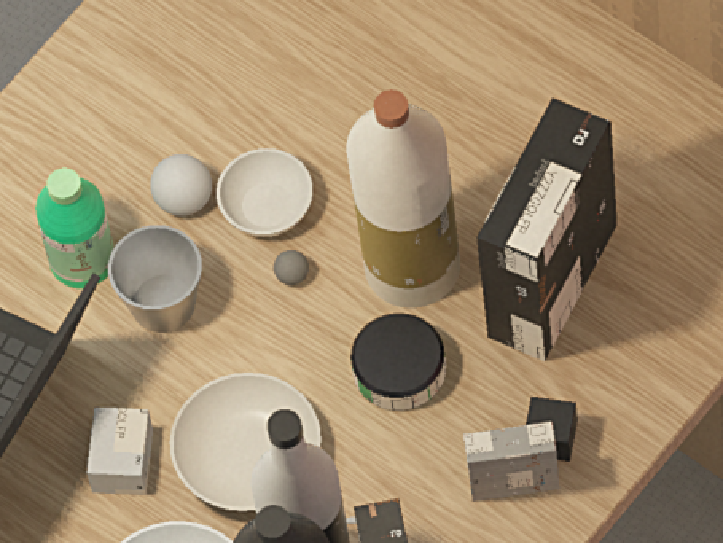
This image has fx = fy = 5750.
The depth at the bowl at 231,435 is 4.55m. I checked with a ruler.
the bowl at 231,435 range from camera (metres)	4.55
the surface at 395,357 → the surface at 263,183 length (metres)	0.21
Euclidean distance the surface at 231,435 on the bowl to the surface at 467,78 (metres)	0.37
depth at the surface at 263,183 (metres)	4.65
